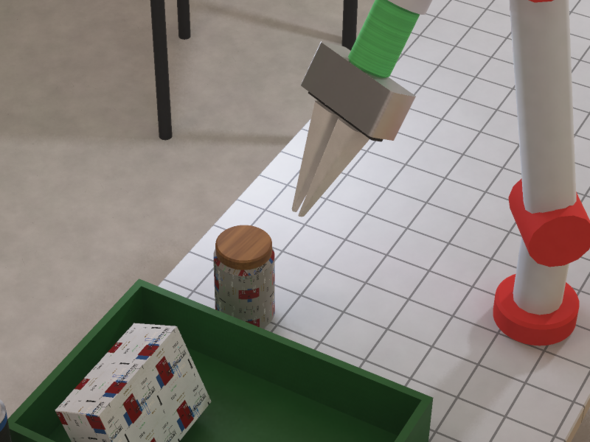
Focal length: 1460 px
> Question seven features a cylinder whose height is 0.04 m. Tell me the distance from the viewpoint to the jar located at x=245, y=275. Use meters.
1.68 m
